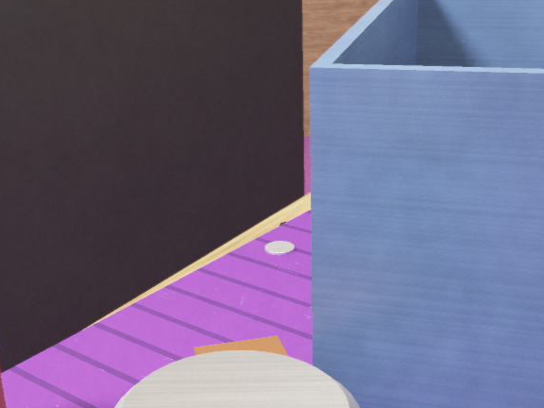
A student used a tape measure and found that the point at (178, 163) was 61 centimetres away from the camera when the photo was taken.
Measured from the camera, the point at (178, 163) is 61 centimetres away.
